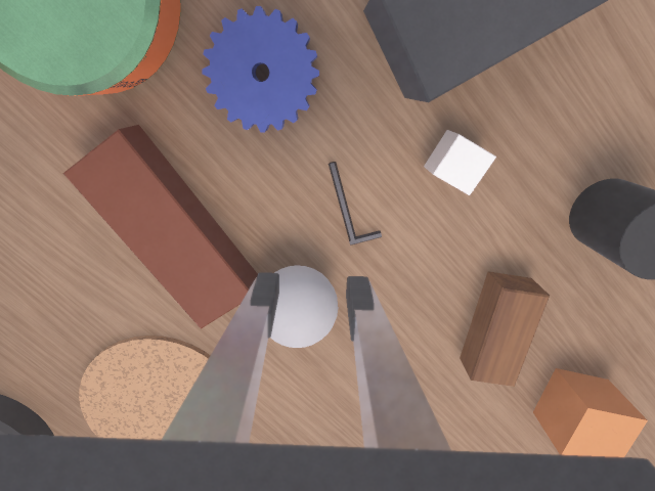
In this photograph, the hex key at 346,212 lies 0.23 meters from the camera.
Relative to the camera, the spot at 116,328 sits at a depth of 0.26 meters.
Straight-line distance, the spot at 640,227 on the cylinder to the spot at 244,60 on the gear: 0.19 meters.
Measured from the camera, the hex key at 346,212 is 0.23 meters away.
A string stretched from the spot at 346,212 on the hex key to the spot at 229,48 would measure 0.1 meters.
